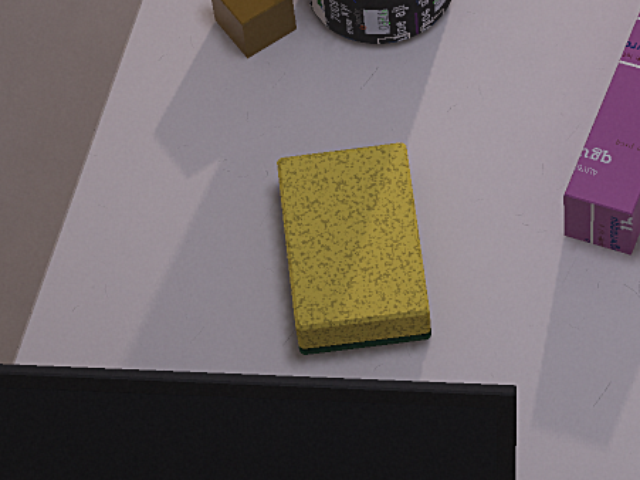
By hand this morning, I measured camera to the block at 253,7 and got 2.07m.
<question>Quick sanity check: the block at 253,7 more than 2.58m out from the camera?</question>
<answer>No</answer>
